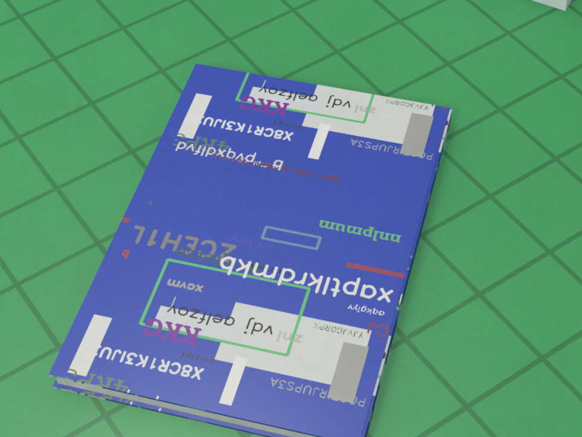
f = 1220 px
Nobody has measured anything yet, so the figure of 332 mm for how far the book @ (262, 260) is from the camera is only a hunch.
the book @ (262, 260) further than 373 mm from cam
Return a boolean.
True
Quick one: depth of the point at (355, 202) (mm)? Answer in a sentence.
The depth of the point at (355, 202) is 543 mm.
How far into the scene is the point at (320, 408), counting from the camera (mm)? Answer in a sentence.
The scene depth at the point at (320, 408) is 475 mm.
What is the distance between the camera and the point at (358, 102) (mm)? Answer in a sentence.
The depth of the point at (358, 102) is 583 mm.
